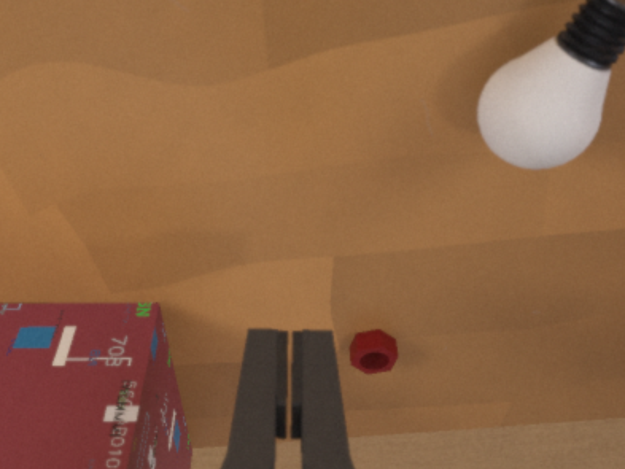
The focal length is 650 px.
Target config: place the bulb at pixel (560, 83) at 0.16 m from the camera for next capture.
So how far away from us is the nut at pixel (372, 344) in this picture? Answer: I'd estimate 0.199 m.
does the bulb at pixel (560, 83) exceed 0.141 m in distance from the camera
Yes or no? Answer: no
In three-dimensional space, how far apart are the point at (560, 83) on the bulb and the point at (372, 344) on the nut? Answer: 0.102 m
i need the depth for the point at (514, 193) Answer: Roughly 0.165 m.
